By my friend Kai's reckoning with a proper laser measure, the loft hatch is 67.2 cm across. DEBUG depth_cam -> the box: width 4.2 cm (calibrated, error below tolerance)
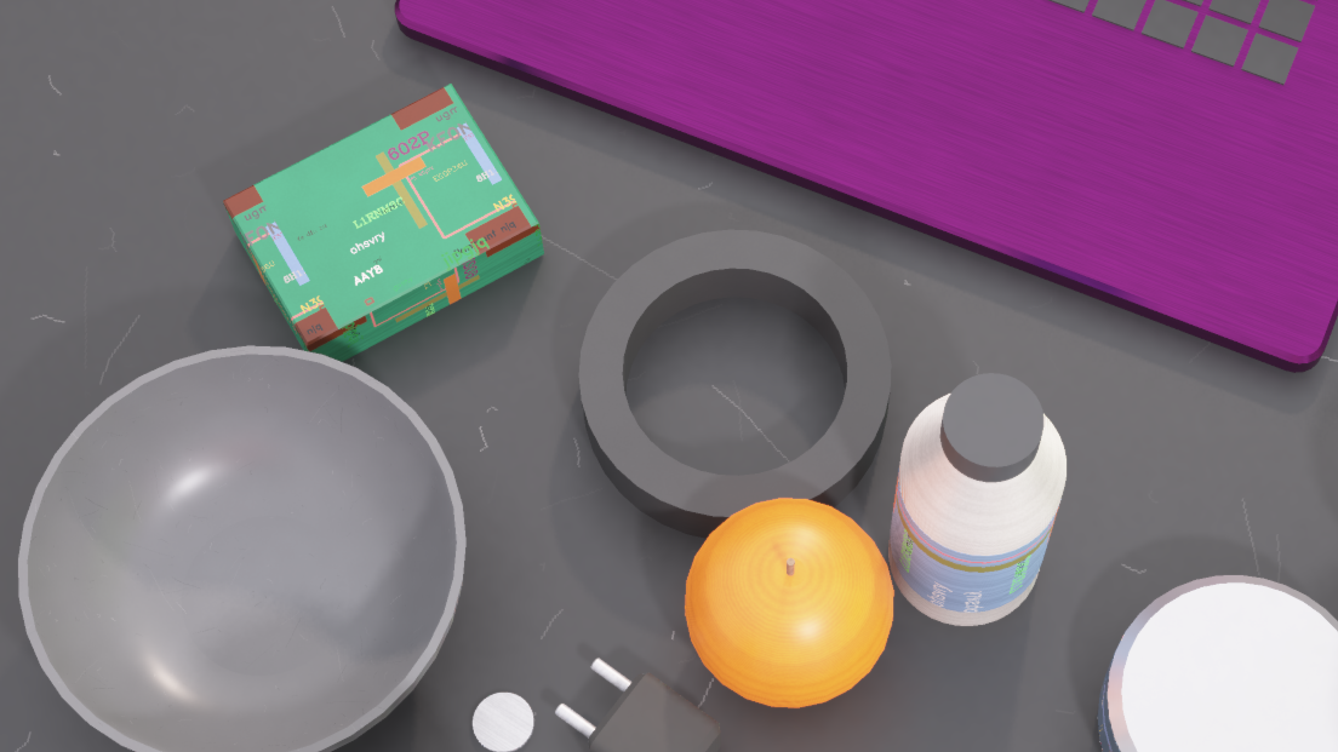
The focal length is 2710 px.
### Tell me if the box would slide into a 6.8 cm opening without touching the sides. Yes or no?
Yes.

